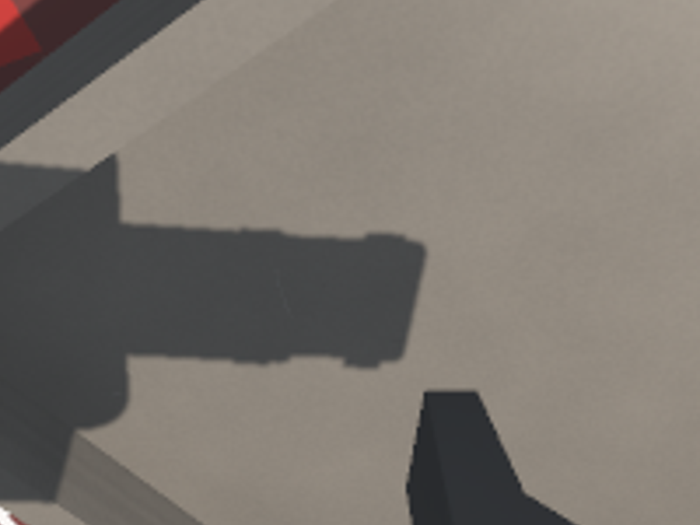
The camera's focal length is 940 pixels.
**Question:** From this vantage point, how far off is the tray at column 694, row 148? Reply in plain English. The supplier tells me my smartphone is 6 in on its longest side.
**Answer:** It's about 4 in away.

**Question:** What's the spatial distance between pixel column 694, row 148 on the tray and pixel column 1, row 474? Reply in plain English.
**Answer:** I'd say 4 in.

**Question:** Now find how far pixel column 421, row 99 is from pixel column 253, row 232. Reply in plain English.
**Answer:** The distance is about 1 in.

